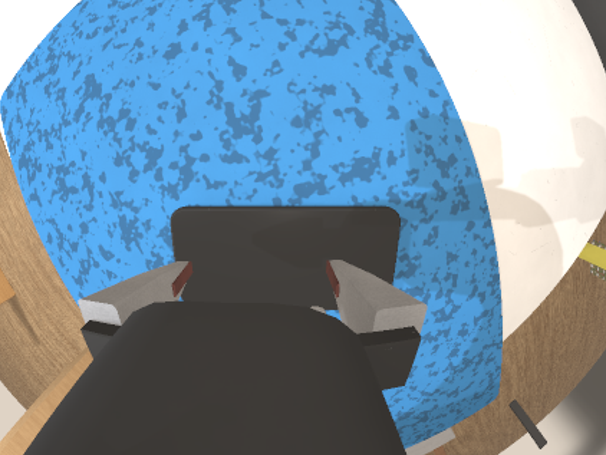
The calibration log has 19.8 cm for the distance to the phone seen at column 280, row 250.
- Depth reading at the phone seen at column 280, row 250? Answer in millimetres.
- 198 mm.
